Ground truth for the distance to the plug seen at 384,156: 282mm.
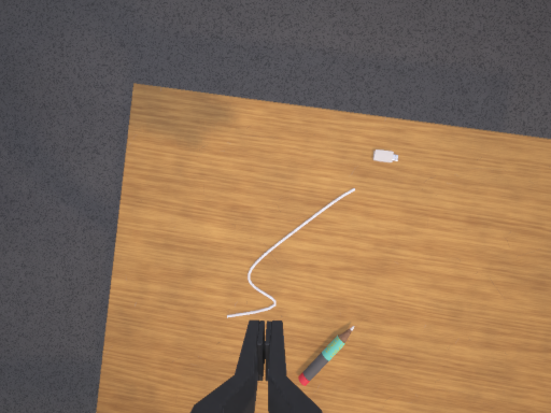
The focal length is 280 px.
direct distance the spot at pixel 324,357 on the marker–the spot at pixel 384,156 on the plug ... 218mm
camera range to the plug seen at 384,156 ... 282mm
